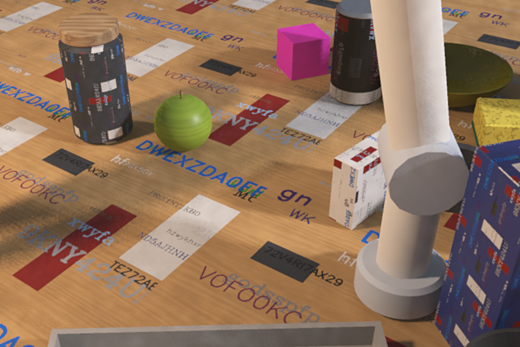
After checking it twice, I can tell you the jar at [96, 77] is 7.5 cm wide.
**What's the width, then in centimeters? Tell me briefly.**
According to the information above, 7.5 cm.

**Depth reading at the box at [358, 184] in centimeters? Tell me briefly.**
The camera is 66.4 cm from the box at [358, 184].

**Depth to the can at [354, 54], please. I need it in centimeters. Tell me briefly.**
86 cm.

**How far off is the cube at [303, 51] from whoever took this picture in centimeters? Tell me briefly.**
The camera is 95.1 cm from the cube at [303, 51].

